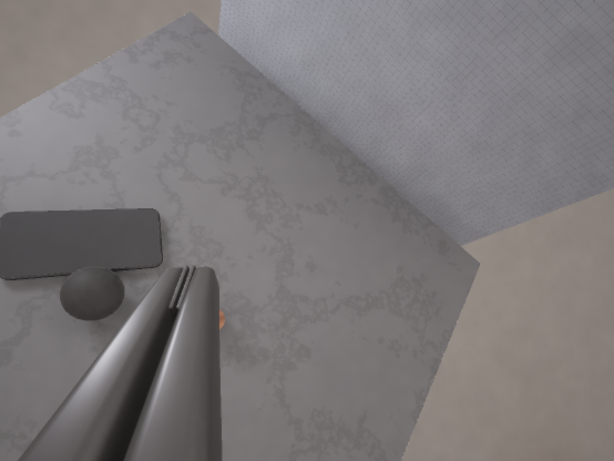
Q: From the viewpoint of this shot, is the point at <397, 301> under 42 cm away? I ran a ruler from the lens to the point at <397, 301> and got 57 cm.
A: nope
